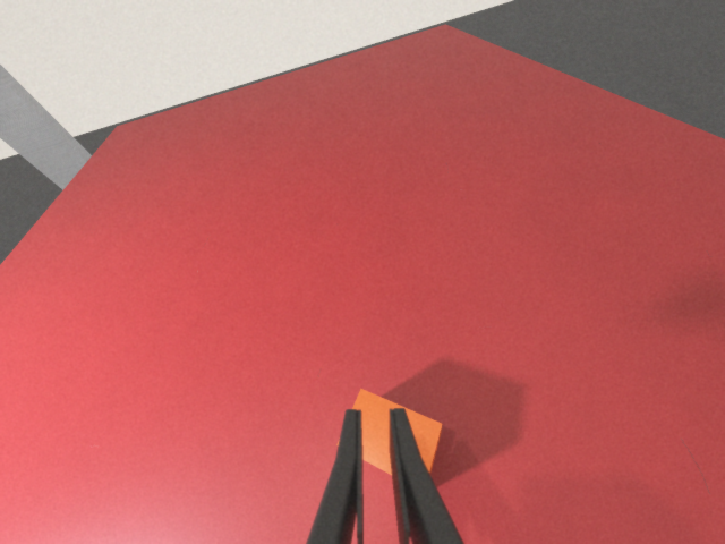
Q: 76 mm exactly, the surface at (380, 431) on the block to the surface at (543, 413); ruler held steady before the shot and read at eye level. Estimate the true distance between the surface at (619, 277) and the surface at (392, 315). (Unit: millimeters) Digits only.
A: 130
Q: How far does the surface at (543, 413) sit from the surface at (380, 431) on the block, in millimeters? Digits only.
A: 76
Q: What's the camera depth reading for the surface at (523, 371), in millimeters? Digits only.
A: 139
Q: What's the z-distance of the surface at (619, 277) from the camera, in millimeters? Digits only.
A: 160
